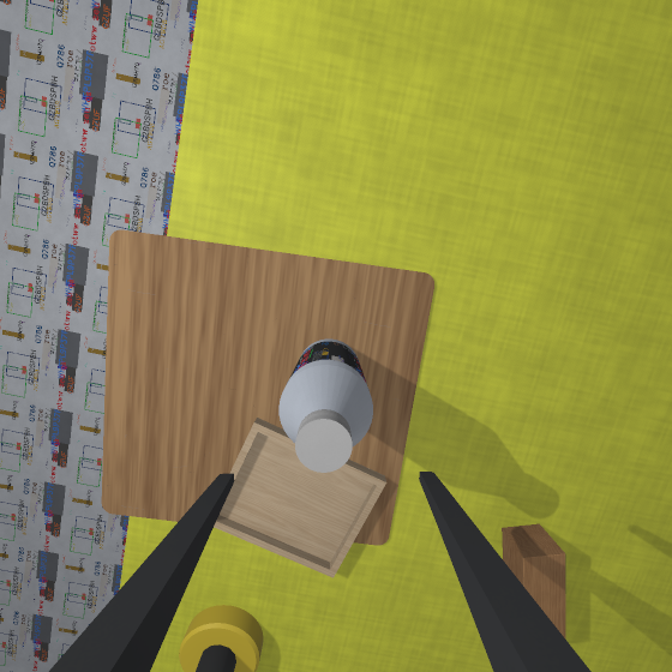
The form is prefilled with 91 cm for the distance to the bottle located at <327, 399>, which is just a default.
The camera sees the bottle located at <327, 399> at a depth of 18.4 cm.
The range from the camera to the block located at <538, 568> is 31 cm.
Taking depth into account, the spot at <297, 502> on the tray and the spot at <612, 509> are 35 cm apart.
